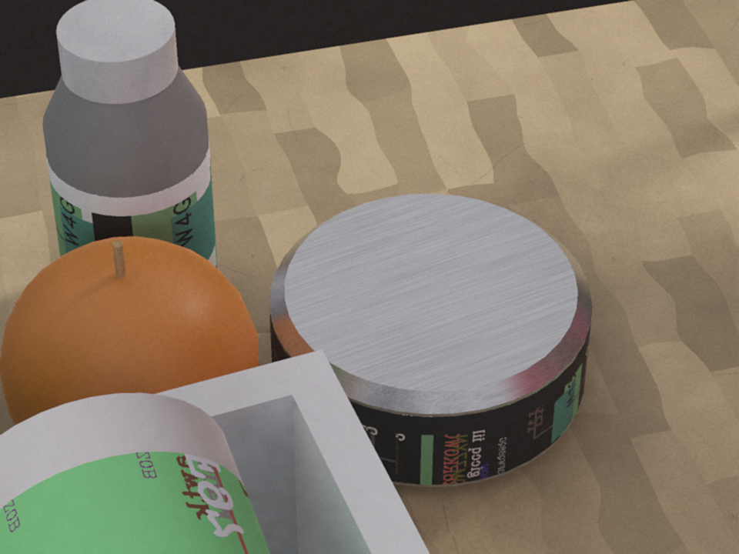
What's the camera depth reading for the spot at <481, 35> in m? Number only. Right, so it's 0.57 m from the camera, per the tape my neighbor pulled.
0.57
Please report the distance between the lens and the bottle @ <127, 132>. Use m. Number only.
0.433
